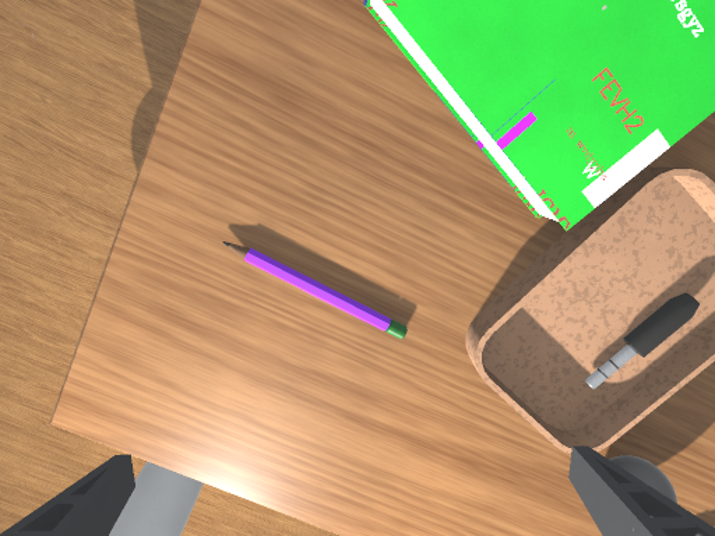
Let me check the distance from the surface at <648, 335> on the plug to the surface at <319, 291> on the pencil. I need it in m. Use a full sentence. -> The 3D distance between the surface at <648, 335> on the plug and the surface at <319, 291> on the pencil comes to 0.17 m.
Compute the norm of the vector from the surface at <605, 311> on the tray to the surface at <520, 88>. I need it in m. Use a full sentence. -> As the crow flies, the surface at <605, 311> on the tray to the surface at <520, 88> is 0.13 m.
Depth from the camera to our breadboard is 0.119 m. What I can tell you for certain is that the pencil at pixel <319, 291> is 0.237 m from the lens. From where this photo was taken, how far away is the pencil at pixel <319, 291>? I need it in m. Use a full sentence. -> The pencil at pixel <319, 291> sits 0.237 m from the camera.
